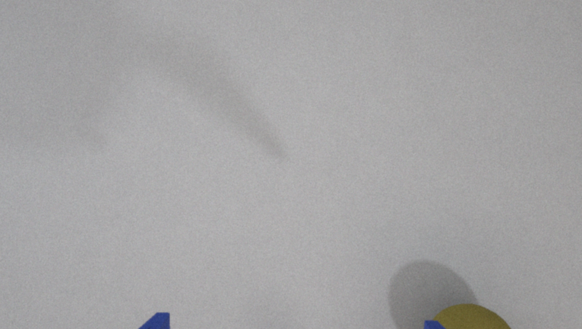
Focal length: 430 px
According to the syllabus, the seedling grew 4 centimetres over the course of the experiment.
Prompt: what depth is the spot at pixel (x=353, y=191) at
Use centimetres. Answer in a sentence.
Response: The camera sees the spot at pixel (x=353, y=191) at a depth of 24 centimetres.

